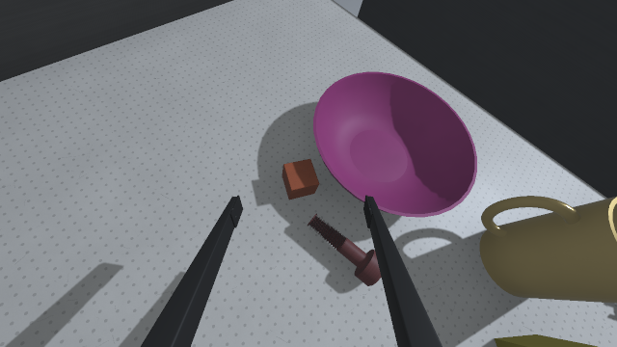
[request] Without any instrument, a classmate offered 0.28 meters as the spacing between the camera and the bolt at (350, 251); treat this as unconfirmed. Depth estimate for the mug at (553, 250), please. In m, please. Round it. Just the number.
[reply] 0.19
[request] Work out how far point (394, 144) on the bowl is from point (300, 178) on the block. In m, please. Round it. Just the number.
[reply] 0.15
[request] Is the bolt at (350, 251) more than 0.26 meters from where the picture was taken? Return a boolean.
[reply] false
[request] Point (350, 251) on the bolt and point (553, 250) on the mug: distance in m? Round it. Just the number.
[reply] 0.17
